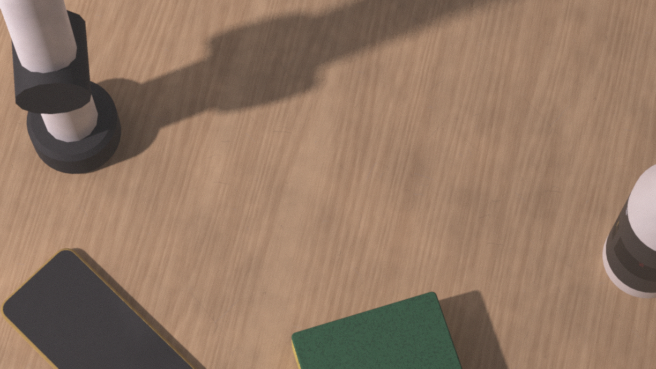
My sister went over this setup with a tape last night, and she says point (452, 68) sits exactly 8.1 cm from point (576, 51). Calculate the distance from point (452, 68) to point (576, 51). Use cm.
8.1
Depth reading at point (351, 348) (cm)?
94.3
